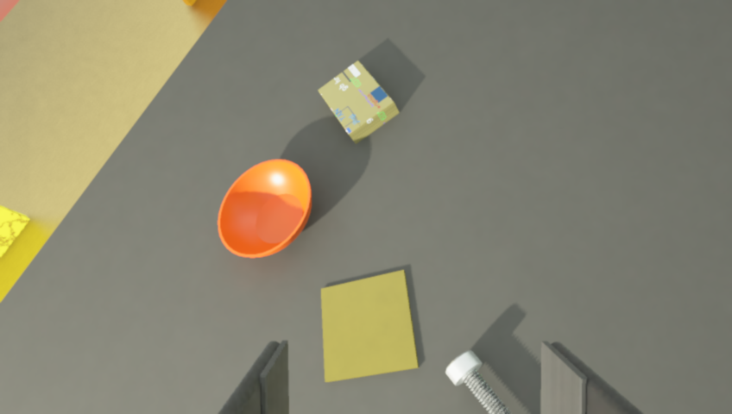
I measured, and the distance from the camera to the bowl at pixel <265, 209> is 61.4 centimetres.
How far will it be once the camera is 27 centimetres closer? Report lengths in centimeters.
34.4 centimetres

